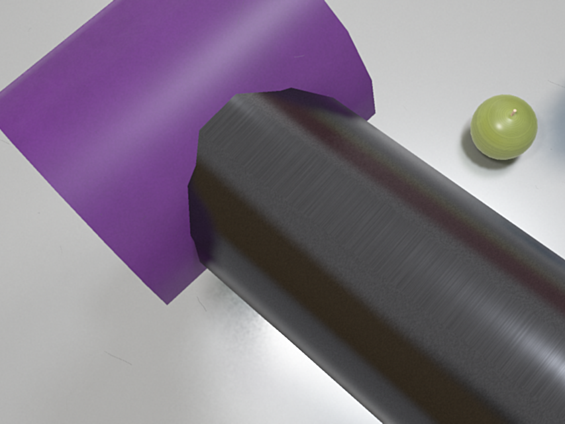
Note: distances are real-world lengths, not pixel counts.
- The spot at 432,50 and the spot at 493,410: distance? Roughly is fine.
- About 24 in.
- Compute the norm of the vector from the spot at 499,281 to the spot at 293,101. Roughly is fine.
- About 3 in.
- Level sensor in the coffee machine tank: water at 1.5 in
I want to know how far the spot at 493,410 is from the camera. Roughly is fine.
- About 6 in.
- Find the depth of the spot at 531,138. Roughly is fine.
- About 26 in.
